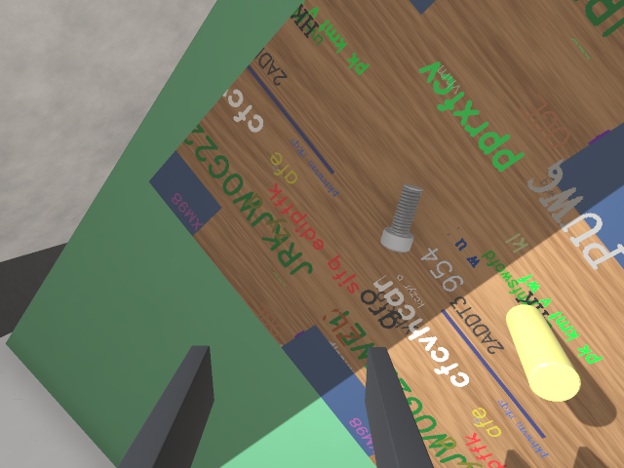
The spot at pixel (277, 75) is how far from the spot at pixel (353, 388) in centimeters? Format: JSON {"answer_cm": 30.1}
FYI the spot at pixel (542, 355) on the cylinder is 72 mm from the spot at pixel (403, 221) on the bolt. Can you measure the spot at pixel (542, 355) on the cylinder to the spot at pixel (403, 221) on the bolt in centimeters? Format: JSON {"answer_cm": 7.2}
